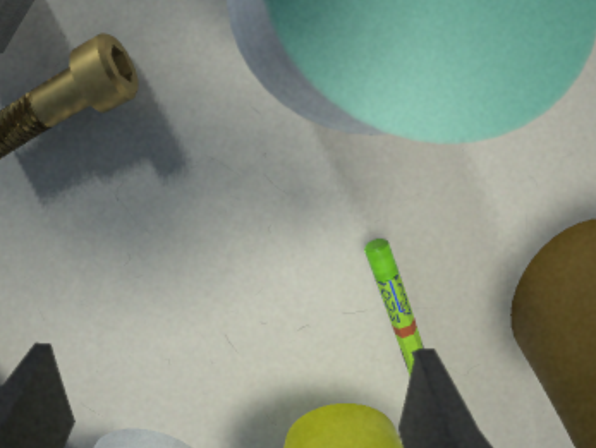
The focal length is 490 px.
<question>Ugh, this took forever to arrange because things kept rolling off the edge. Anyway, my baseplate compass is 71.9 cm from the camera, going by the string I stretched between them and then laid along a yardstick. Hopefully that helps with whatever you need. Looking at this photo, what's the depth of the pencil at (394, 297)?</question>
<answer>Roughly 18.2 cm from the viewpoint.</answer>
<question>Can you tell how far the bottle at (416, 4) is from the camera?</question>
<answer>It's about 3.6 cm away.</answer>
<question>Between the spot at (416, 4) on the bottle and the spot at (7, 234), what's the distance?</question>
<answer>Somewhere around 19.5 cm.</answer>
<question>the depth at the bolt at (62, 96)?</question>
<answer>I'd say 14 cm.</answer>
